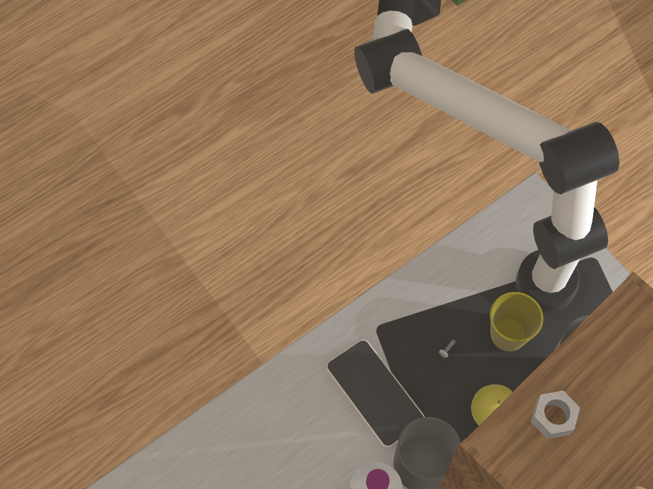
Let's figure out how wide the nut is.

0.043 meters

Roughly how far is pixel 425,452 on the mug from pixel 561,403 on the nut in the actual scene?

0.572 meters

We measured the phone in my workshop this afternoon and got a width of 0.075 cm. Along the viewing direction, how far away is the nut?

1.07 meters

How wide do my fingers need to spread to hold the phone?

It looks closer to 0.075 meters, so I'd double-check that 0.075 cm.

